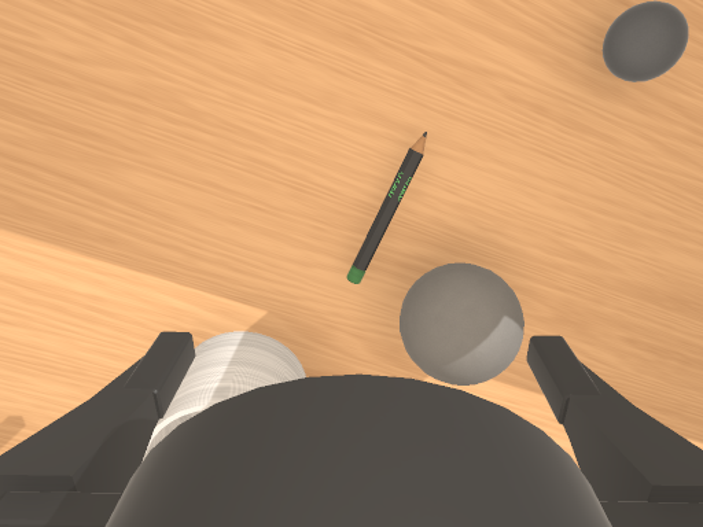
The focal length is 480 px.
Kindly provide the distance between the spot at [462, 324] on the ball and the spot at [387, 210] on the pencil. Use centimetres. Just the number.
8.4
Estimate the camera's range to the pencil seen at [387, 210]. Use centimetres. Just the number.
29.3
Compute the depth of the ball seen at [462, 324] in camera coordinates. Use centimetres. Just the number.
25.5
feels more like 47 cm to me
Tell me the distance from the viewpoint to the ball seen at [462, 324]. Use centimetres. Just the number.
25.5
